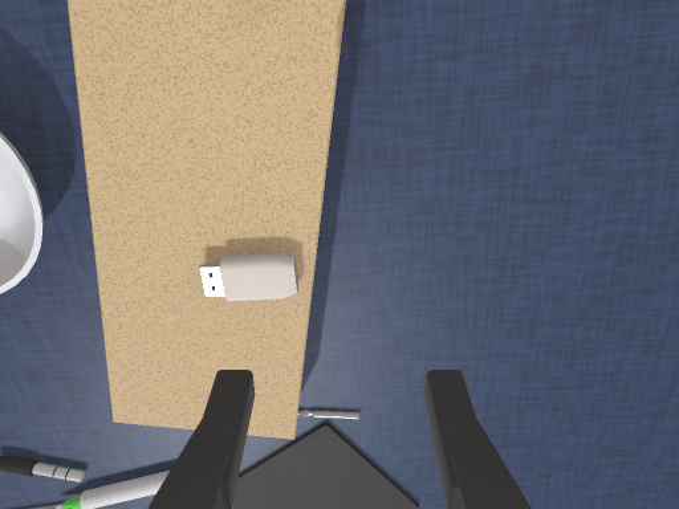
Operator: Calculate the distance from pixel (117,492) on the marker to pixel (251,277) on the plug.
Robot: About 8 in.
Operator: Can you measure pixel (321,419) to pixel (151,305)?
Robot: About 5 in.
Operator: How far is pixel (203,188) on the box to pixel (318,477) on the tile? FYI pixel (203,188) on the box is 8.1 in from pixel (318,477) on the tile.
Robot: 8.1 in.
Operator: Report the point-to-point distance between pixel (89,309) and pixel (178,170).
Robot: About 4.5 in.
